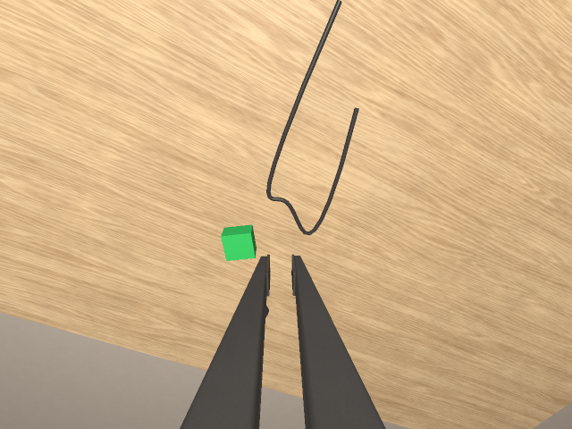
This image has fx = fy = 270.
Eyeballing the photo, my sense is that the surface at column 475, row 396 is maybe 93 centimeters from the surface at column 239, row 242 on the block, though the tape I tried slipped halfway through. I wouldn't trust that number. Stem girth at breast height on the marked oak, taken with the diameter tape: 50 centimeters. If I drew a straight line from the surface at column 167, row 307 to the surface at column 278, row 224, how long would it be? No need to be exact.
Approx. 26 centimeters
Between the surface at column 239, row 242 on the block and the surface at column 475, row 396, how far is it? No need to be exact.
Approx. 67 centimeters
